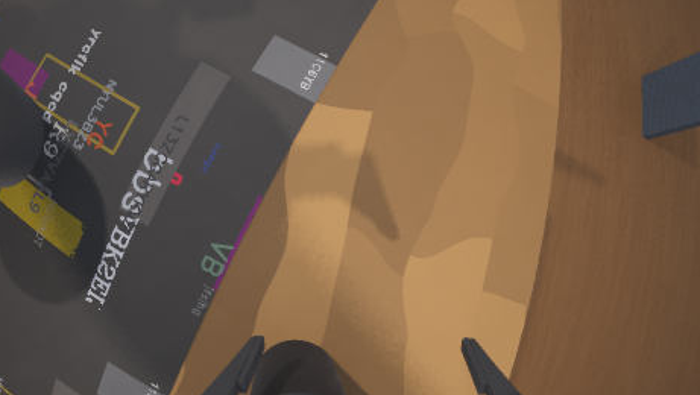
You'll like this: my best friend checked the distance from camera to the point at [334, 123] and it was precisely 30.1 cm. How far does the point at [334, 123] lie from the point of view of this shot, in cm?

30.1 cm.

